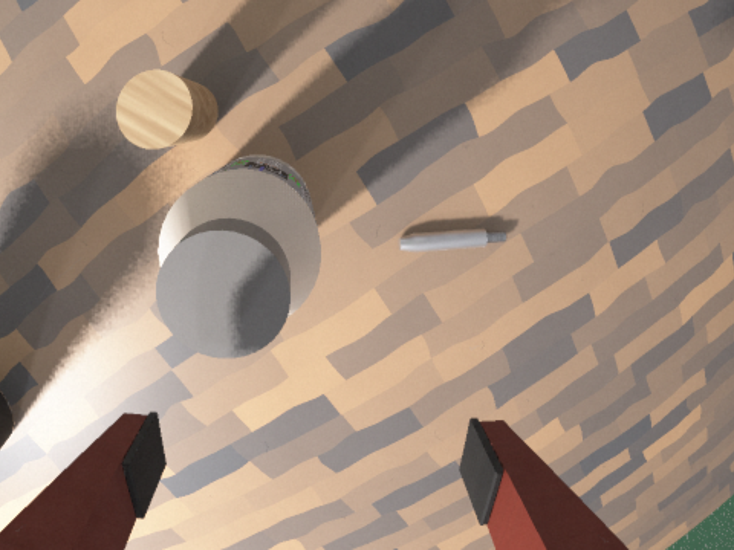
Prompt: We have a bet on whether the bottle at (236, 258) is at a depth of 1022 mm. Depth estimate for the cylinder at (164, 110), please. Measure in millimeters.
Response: roughly 136 mm

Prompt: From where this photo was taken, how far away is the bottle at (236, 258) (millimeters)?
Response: roughly 97 mm

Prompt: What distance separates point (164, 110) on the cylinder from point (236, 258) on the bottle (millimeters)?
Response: roughly 72 mm

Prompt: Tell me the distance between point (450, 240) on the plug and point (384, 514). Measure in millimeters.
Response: roughly 176 mm

